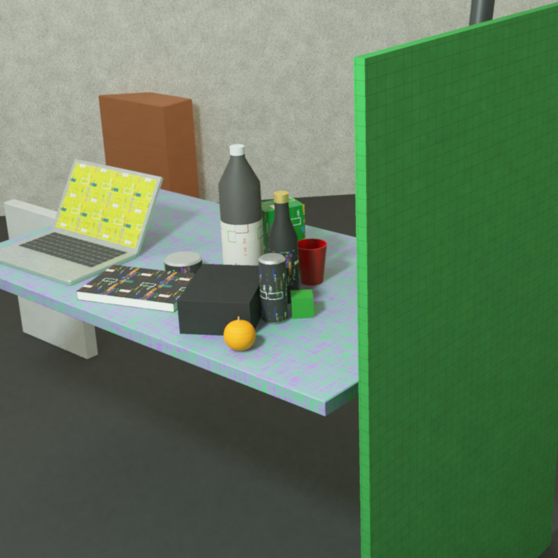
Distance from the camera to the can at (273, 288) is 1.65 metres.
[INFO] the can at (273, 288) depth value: 1.65 metres
